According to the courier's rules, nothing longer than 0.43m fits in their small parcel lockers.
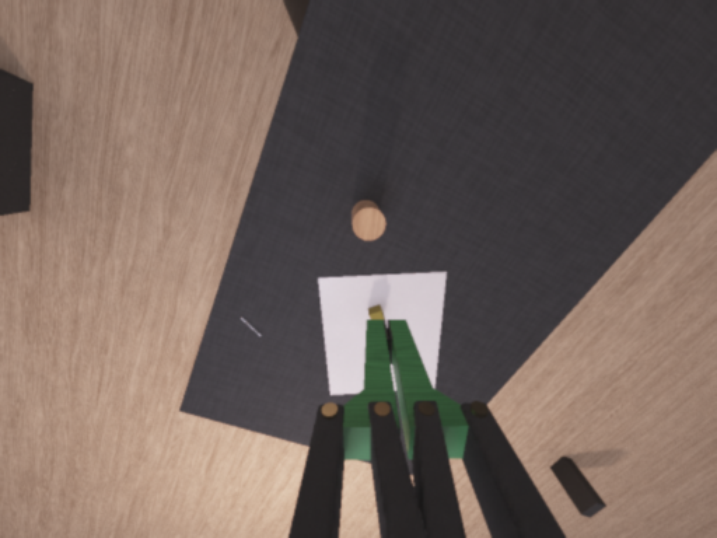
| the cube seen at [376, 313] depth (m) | 0.48 |
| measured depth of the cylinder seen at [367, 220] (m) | 0.36 |
